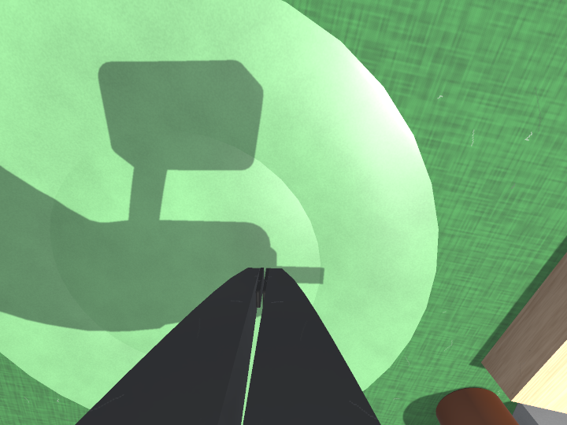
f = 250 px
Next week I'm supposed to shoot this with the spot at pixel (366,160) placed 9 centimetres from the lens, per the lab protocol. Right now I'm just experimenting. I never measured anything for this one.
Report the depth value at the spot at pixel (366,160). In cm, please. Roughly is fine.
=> 11
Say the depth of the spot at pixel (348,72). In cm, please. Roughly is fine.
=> 9
